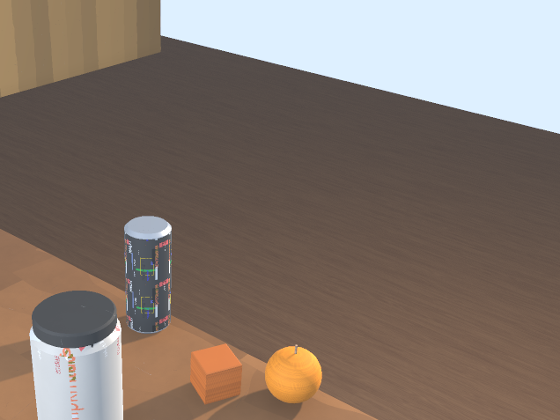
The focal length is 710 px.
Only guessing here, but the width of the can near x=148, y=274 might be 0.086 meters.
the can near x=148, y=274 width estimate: 0.051 meters
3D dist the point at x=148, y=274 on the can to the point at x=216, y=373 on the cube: 0.148 meters
